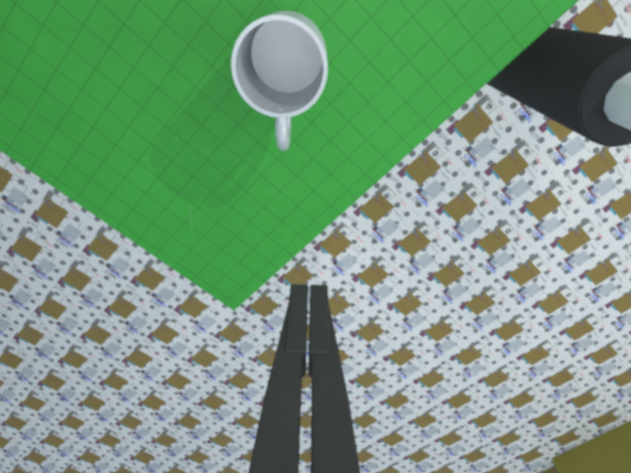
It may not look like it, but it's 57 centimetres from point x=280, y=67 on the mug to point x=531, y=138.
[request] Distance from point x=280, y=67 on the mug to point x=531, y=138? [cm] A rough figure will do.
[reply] 57 centimetres
